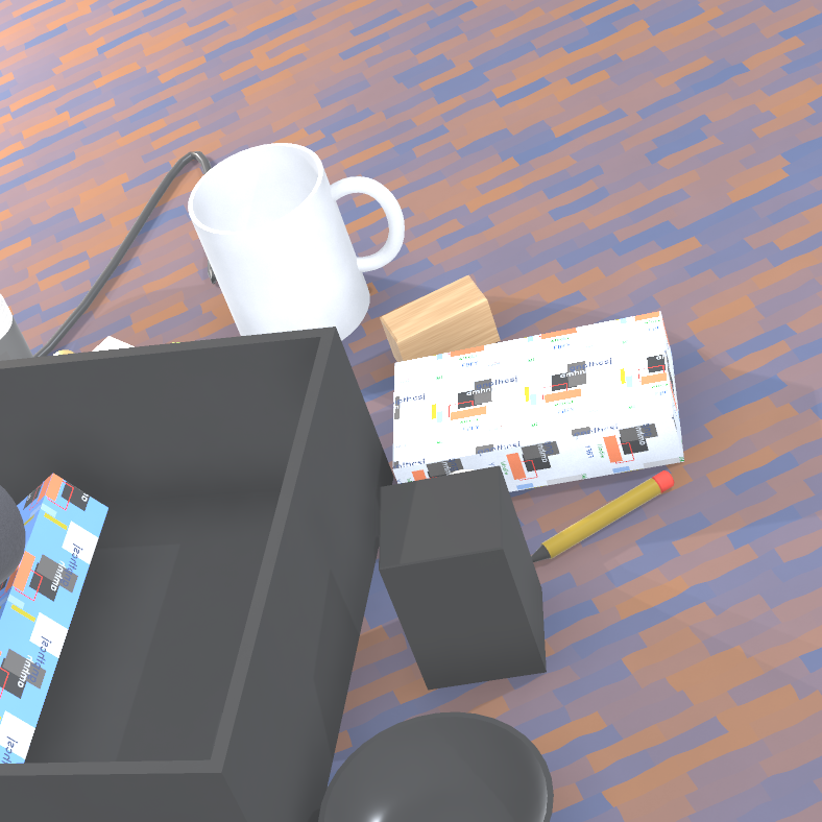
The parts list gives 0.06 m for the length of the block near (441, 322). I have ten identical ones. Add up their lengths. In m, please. 0.6 m
